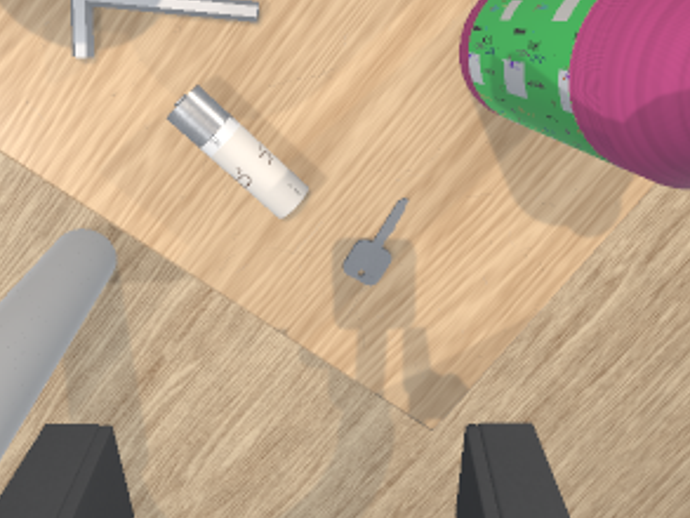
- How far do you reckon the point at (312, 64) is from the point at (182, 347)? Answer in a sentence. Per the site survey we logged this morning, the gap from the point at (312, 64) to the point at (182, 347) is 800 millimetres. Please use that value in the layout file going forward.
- It comes to 800 millimetres.
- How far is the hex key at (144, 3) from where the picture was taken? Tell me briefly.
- 271 millimetres.
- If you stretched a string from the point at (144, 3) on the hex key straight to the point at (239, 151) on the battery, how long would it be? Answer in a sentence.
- It comes to 75 millimetres.
